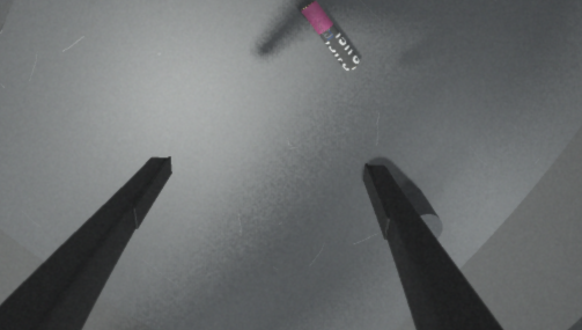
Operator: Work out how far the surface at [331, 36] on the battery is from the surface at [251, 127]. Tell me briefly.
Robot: Just about 0.074m.
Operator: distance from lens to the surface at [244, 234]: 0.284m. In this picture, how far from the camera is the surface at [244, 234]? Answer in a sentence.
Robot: The camera is 0.284m from the surface at [244, 234].
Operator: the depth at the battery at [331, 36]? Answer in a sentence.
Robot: It's 0.224m away.
